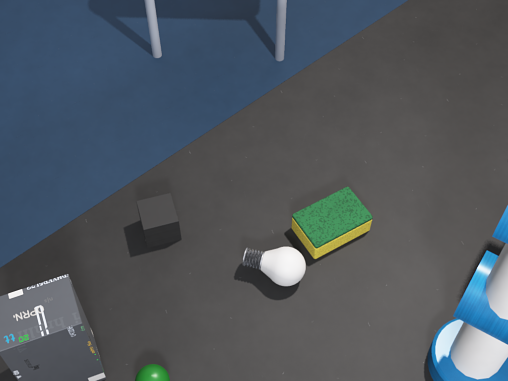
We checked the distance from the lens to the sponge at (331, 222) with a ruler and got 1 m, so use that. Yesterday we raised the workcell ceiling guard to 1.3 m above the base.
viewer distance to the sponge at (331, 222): 1 m
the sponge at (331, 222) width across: 0.067 m
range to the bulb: 0.949 m
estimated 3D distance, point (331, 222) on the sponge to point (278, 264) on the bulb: 0.102 m
